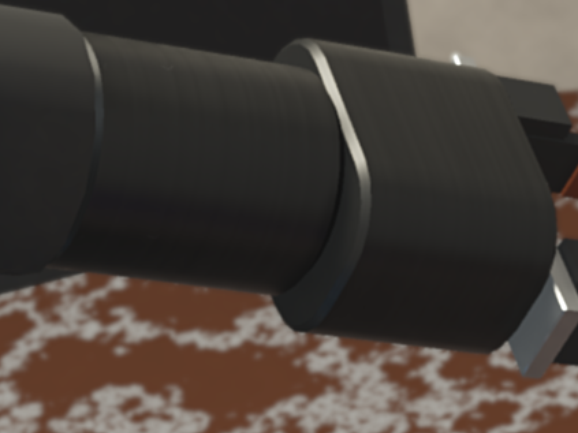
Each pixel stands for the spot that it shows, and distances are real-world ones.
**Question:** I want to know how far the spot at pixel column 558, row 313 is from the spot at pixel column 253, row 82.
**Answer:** 8.8 cm

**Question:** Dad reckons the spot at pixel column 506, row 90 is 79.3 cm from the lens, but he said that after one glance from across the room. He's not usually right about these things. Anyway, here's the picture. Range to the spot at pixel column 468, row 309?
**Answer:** 75.7 cm

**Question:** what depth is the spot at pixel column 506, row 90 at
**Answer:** 80.5 cm

